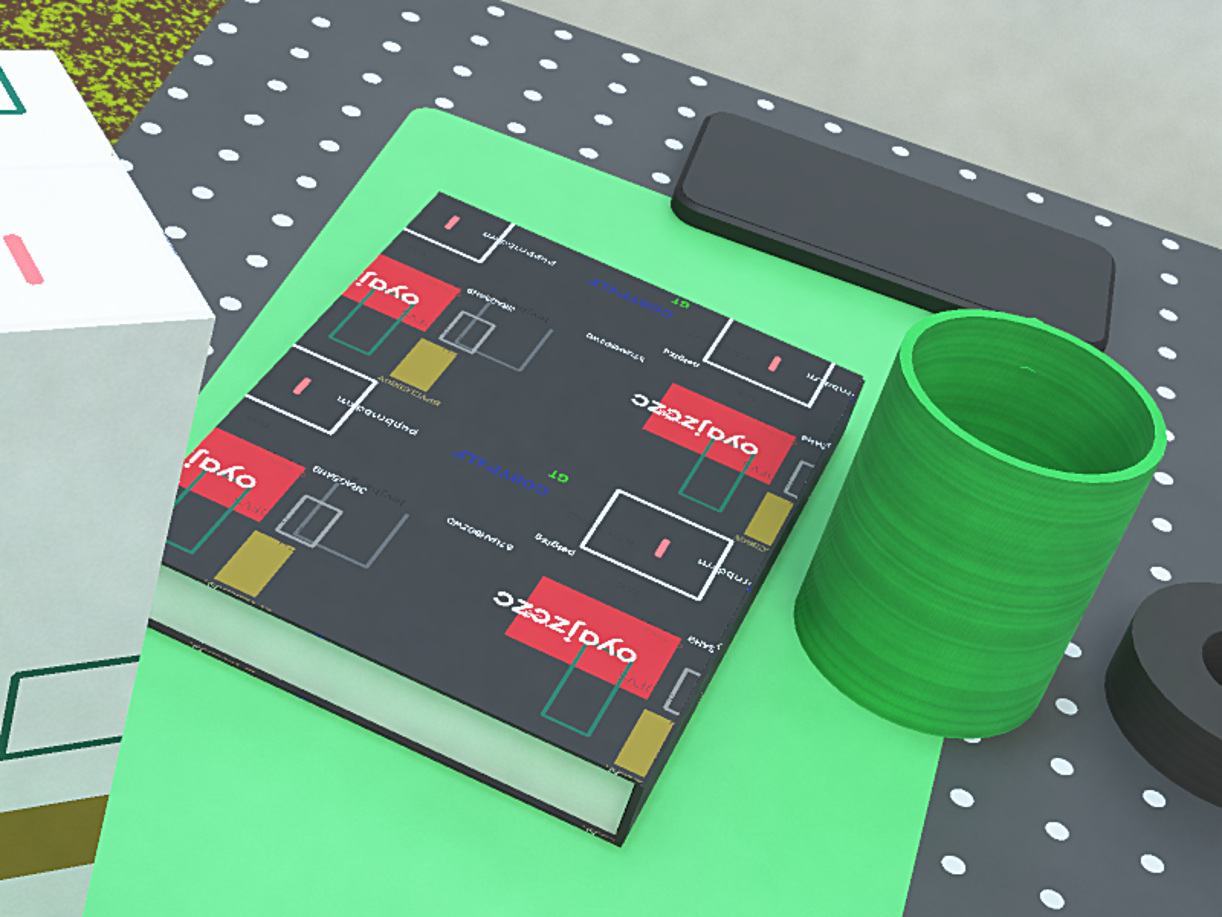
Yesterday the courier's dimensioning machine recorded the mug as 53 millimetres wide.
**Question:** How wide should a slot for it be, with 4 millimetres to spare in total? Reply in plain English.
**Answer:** Going by the figure you gave, it's 57 millimetres.

